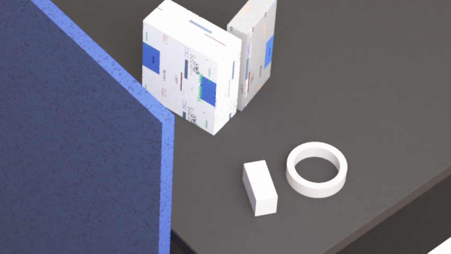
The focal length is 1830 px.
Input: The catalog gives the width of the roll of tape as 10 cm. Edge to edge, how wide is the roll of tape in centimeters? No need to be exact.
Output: 10 cm
